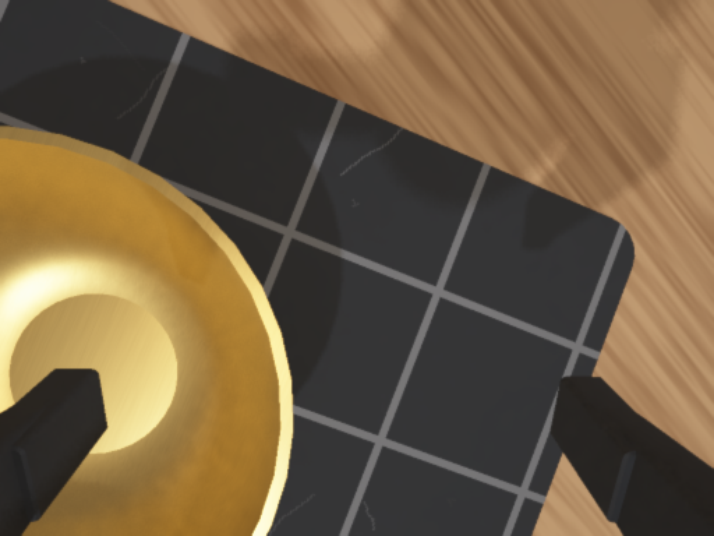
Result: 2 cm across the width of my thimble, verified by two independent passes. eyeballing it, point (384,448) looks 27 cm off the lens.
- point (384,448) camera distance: 17 cm.
